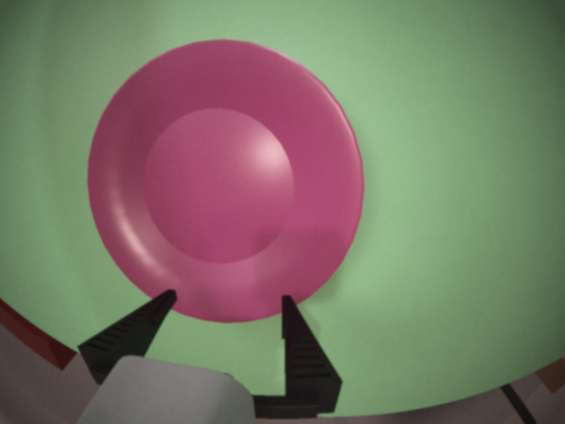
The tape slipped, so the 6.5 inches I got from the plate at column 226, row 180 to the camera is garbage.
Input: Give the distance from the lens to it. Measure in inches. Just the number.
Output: 6.1
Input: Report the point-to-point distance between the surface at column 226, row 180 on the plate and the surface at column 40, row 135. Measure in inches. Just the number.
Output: 7.8
